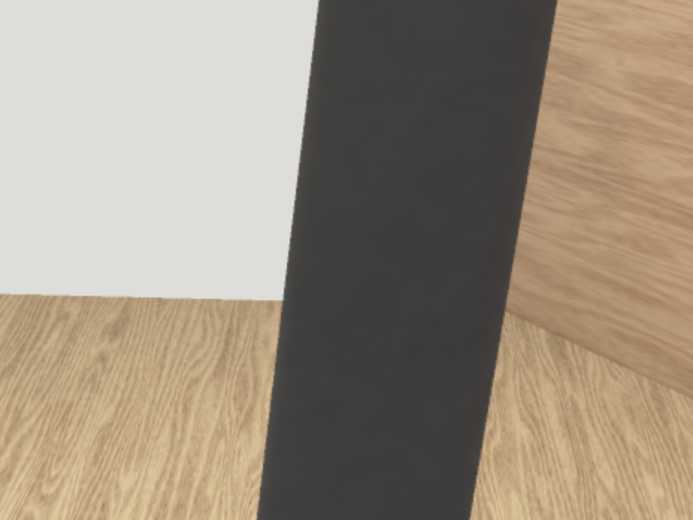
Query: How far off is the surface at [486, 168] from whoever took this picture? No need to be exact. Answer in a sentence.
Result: It's roughly 38 cm from the lens.
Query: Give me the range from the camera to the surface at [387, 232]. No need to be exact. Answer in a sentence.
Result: I'd estimate 38 cm.
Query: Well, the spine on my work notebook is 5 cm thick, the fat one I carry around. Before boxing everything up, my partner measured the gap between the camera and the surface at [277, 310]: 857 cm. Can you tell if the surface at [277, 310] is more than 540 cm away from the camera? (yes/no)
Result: yes
